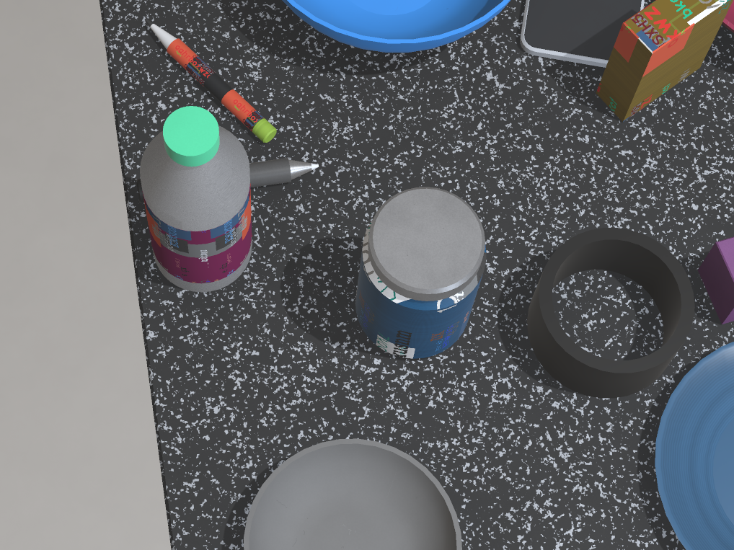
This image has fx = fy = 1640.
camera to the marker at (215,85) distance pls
About 105.5 centimeters.
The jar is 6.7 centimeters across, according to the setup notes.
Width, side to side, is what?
6.7 centimeters wide.
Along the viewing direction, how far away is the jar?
89.6 centimeters from the camera.
